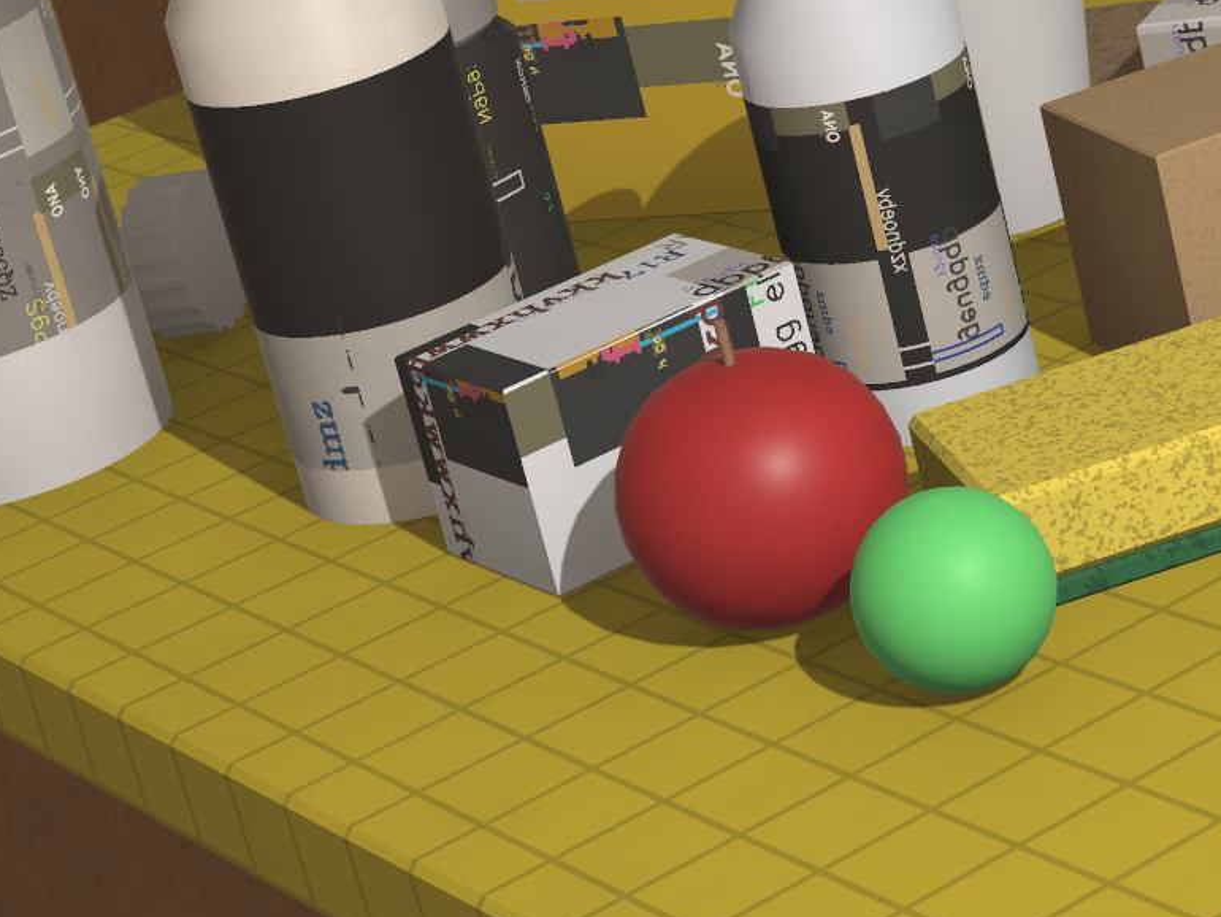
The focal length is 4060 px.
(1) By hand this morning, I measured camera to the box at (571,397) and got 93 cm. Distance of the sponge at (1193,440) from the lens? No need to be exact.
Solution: 86 cm
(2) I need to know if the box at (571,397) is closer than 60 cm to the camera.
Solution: no
